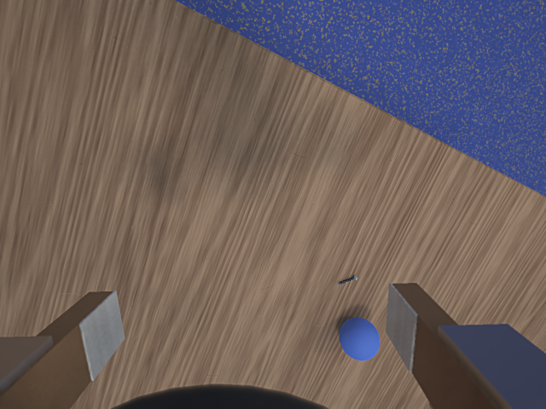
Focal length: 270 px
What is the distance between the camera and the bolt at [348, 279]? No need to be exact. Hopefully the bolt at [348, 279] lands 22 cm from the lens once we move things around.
27 cm
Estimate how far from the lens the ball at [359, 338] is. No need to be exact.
26 cm
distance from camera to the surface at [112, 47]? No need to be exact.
16 cm
